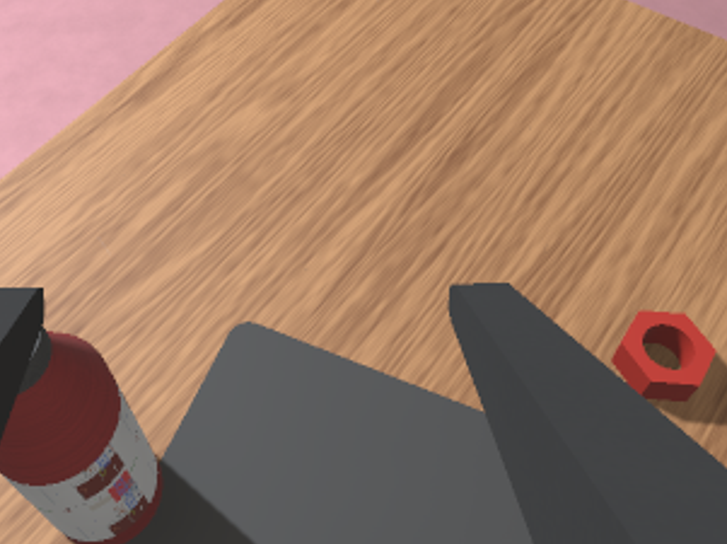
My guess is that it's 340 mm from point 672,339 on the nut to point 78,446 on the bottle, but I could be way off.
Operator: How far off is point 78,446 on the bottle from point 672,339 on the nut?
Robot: Roughly 300 mm.
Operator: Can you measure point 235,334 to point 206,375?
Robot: Roughly 28 mm.
